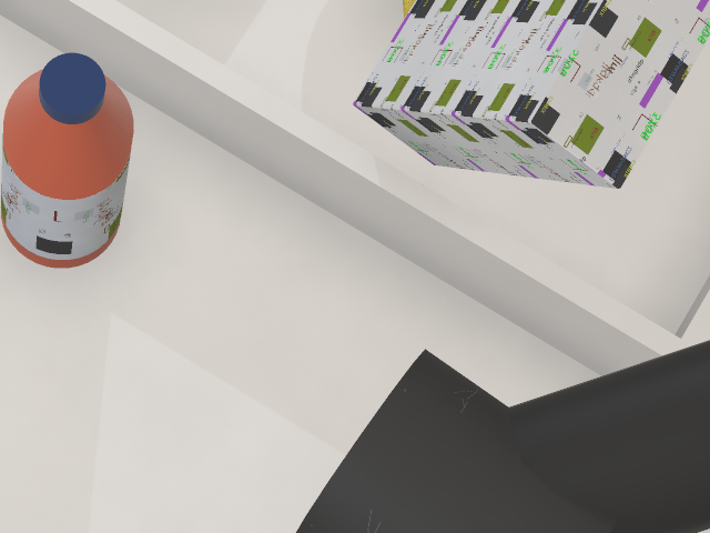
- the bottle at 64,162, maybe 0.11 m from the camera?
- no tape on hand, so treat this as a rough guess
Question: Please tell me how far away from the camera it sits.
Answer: Along the camera's viewing axis, the bottle at 64,162 is 1.46 m out.

